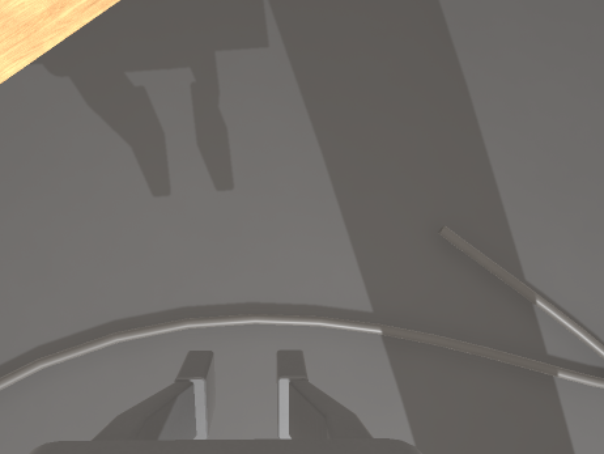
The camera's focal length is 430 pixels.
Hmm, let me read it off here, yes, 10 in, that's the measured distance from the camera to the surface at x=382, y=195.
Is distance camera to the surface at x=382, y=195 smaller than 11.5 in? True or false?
True

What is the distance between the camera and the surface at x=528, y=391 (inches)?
9.3

